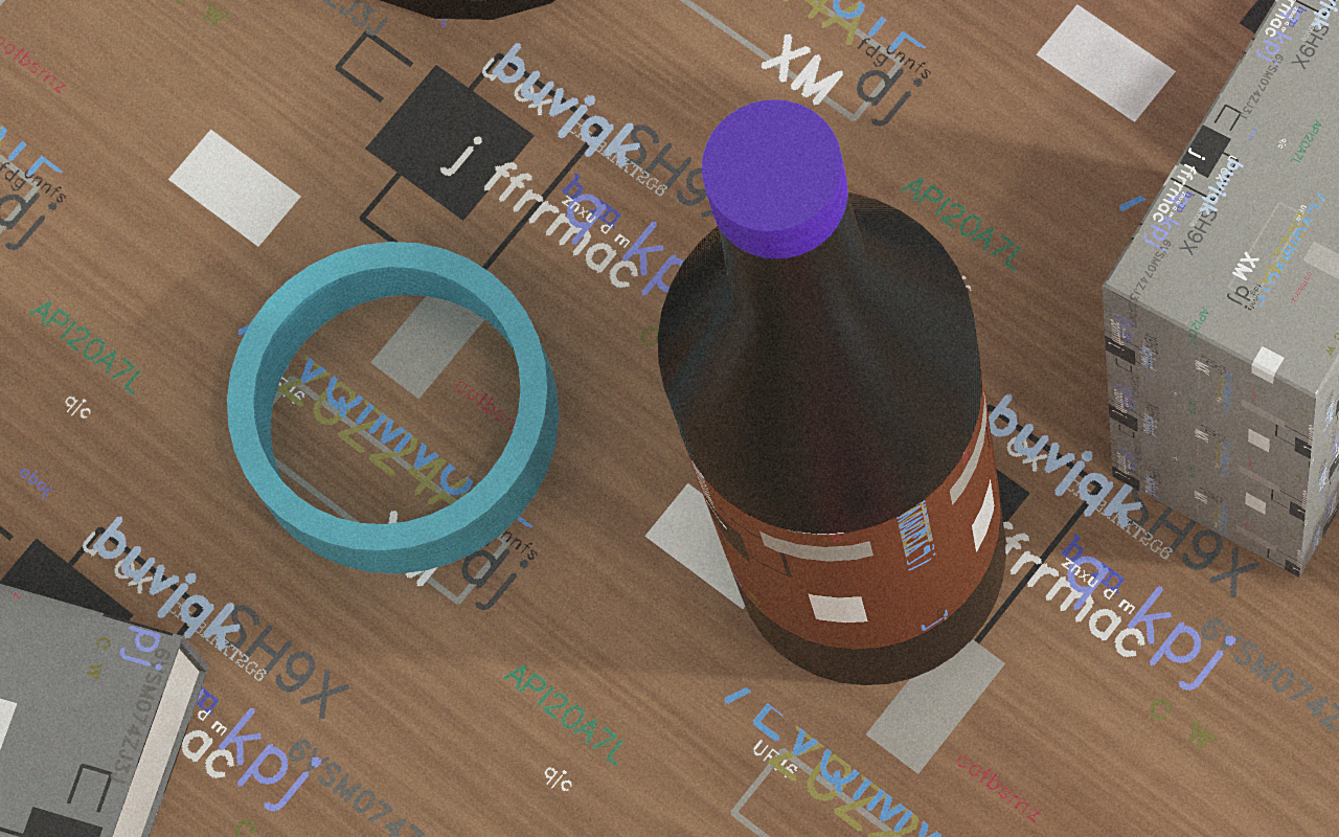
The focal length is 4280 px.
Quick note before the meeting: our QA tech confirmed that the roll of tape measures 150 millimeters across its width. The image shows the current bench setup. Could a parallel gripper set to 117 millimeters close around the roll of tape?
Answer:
nope
